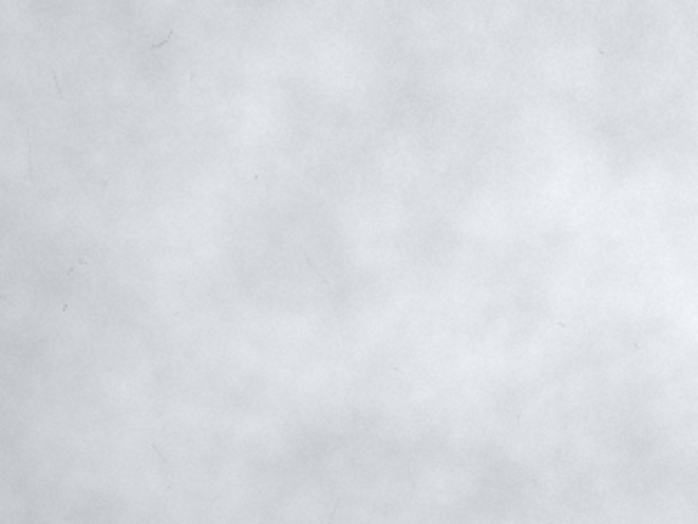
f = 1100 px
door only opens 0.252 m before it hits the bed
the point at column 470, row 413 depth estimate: 0.357 m.
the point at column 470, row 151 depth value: 0.331 m.
